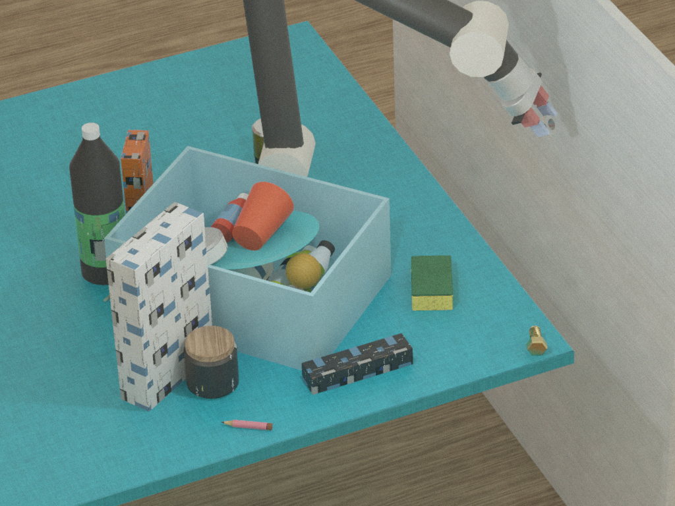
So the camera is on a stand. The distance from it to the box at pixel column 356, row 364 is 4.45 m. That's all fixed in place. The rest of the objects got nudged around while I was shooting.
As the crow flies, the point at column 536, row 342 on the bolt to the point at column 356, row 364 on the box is 0.31 m.
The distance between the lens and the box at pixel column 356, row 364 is 4.45 m.
